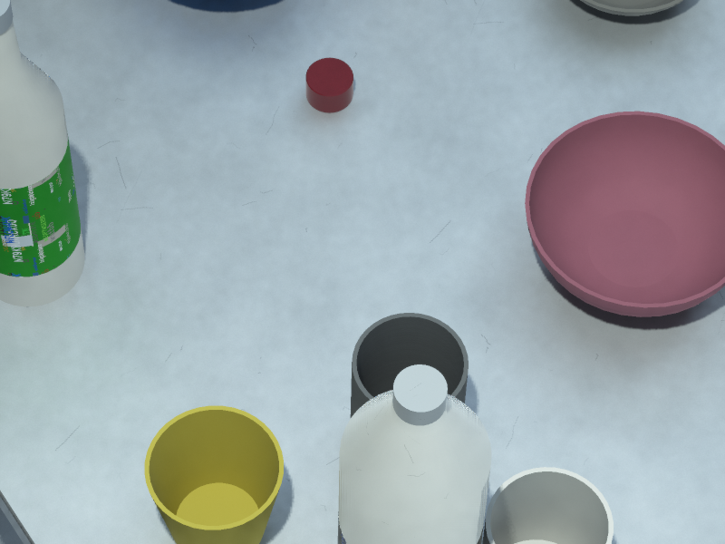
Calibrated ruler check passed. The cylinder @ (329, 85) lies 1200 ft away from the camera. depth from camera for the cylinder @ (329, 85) I think there's been a mix-up: it looks like 6.3 ft, not 1200 ft.
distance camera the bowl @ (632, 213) Depth: 6.2 ft.
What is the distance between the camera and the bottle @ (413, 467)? Looks like 4.8 ft.
